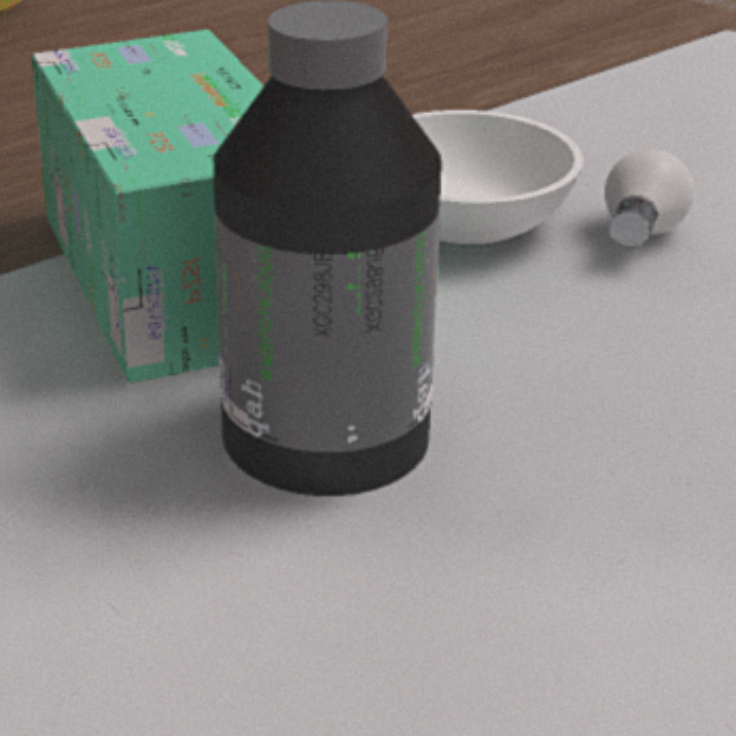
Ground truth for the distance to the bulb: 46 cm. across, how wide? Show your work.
Distance = 46.0 cm (as stated)
Edge pixels: (605, 197), (692, 197)
Apparent size = 692 − 605 = 87 px
Focal length ≈ 1470 px
True size = distance × apparent size ÷ focal length = 46.0 × 87 ÷ 1470 = 2.7 cm
